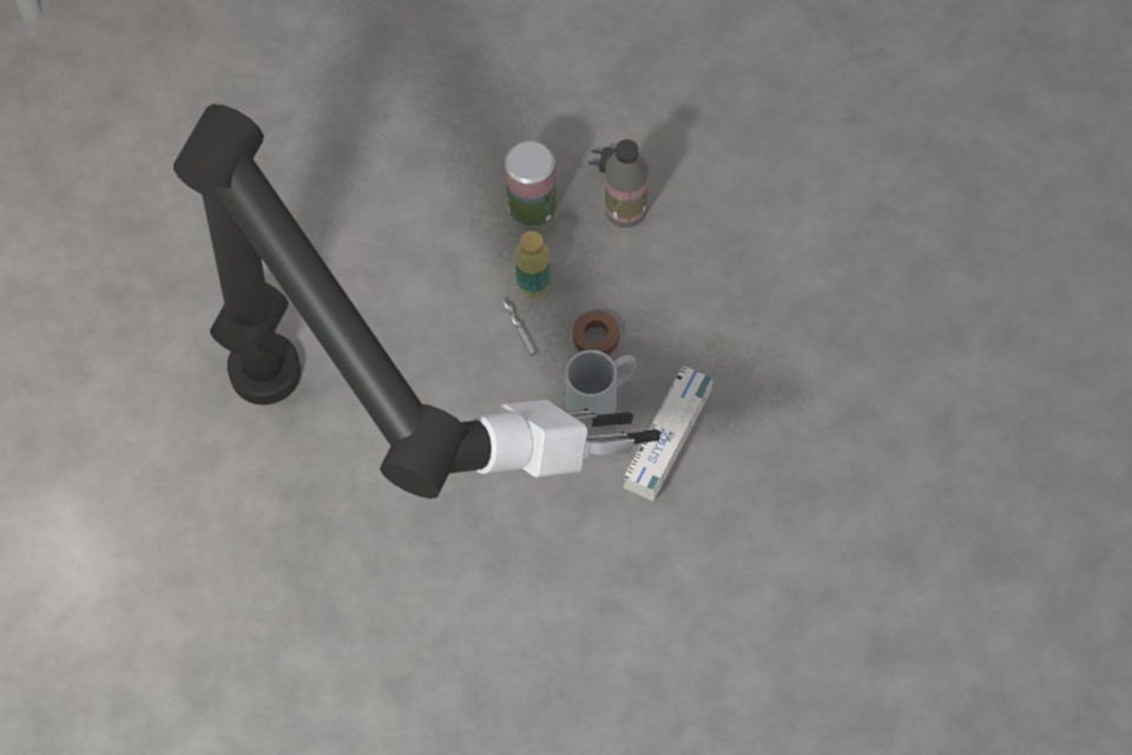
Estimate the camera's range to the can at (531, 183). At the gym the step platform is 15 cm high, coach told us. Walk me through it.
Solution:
Physical size: about 6.4 cm
Endpoints: (506, 183), (555, 182)
Size in the image = sqrt((555 - 506)^2 + (183 - 182)^2) = 49 px
Focal length: about 2370 px
Depth = focal length * physical size / size in the image = 2370 * 6.4 / 49 = 309.6 cm
